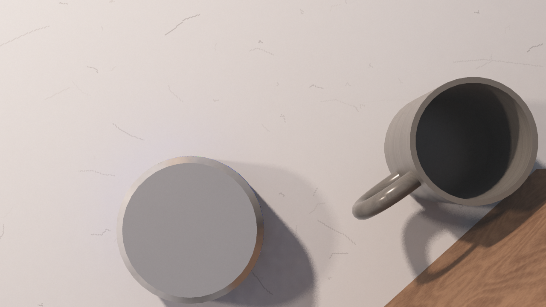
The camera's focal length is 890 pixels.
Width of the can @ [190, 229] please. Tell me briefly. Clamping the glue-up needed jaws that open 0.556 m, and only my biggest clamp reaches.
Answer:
Approximately 0.085 m.
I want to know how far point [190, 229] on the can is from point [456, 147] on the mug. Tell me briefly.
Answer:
approx 0.17 m
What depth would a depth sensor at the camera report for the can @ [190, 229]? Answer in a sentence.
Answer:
It's about 0.51 m away.
